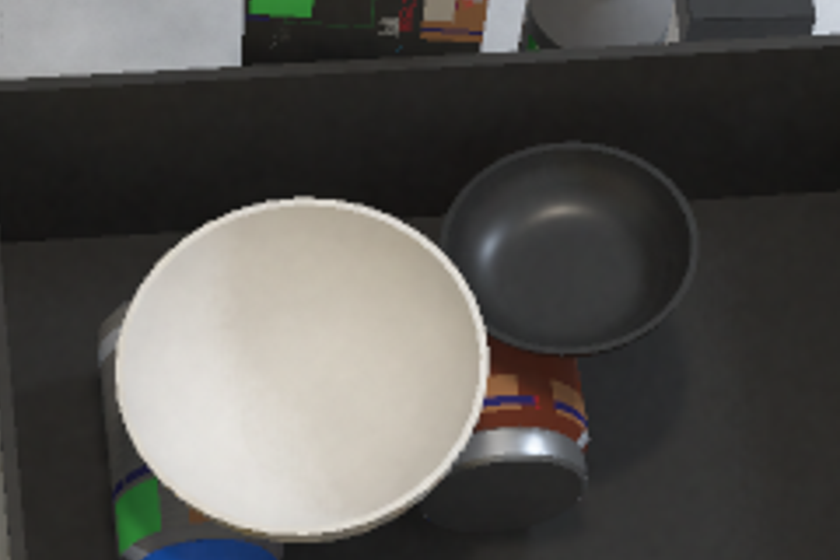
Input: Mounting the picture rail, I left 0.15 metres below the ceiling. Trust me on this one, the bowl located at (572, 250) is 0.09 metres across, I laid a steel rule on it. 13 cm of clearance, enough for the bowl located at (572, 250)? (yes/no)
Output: yes
